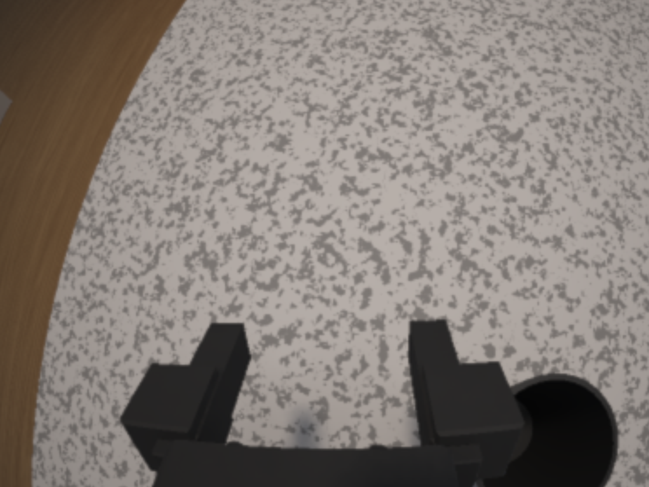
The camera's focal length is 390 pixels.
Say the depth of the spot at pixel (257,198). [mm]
About 310 mm.
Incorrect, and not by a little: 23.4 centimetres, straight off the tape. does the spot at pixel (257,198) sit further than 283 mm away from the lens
No.
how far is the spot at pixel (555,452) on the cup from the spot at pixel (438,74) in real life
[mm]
About 240 mm.
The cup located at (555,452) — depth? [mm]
About 135 mm.
